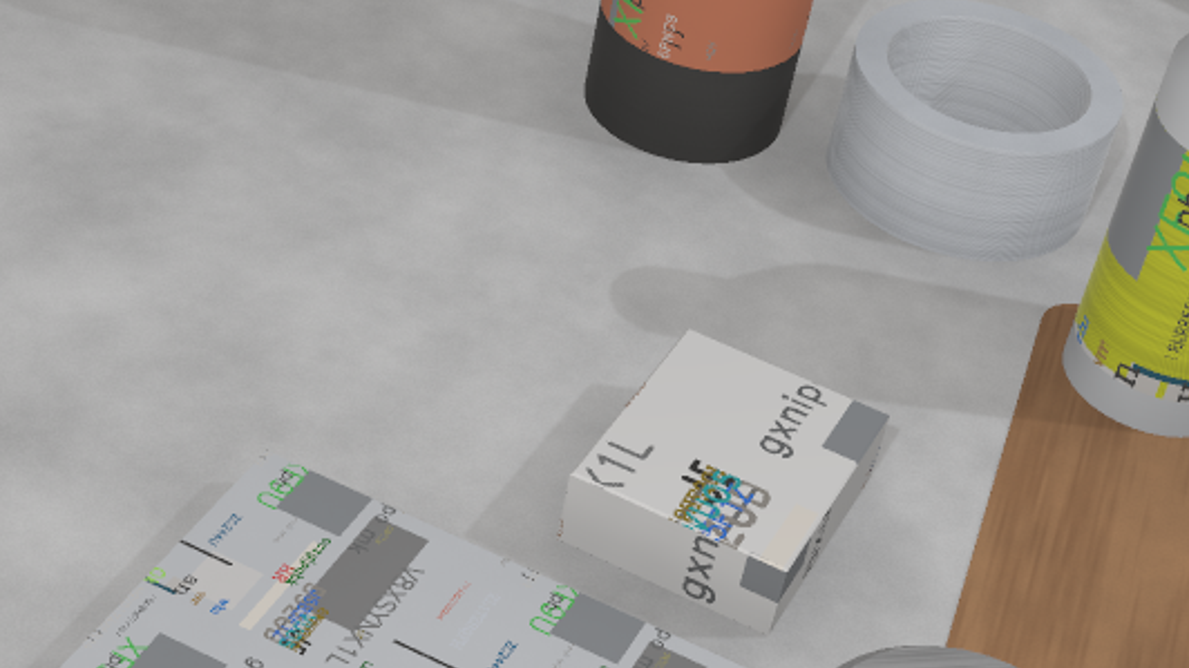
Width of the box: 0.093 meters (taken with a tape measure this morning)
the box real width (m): 0.093
